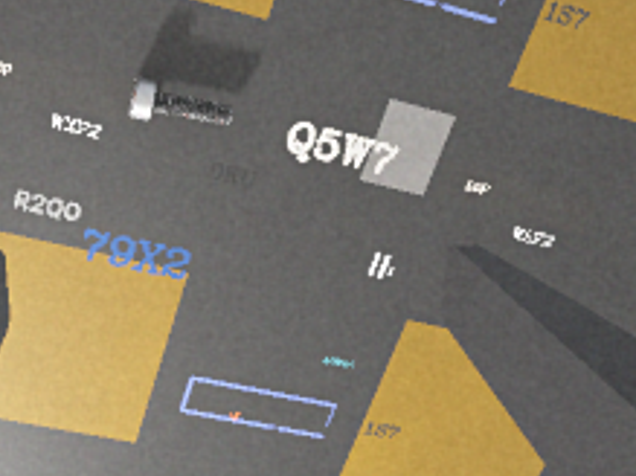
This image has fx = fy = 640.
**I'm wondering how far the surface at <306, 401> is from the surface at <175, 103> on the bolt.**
157 millimetres.

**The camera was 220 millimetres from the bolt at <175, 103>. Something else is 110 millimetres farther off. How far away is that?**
330 millimetres.

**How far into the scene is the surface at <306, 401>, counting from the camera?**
305 millimetres.

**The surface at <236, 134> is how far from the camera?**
242 millimetres.

